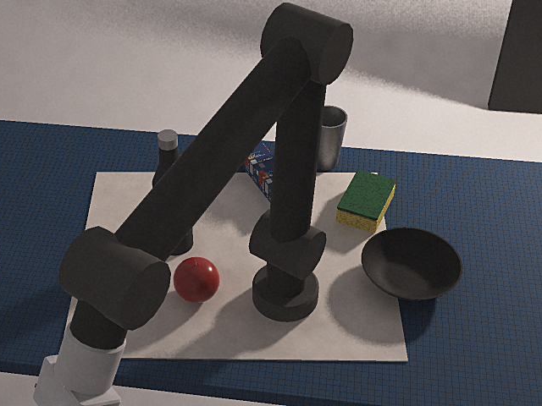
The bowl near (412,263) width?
0.16 meters.

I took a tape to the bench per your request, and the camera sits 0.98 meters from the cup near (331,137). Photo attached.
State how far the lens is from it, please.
0.98 meters.

